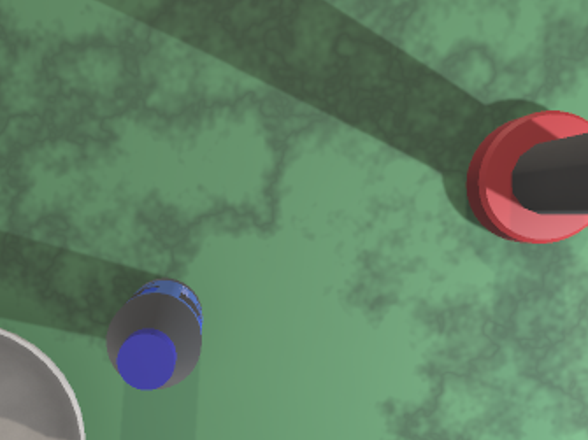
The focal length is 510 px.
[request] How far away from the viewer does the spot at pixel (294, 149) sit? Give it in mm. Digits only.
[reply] 396
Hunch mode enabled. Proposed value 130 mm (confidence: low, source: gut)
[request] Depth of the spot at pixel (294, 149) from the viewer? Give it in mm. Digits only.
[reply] 396
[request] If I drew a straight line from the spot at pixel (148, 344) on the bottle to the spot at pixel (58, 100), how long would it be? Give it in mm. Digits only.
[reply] 217
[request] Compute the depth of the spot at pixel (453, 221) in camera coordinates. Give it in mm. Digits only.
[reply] 416
